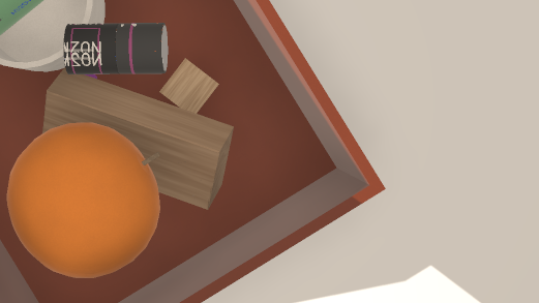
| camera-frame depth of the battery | 698 mm |
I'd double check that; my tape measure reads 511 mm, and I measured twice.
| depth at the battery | 511 mm |
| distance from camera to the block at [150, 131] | 553 mm |
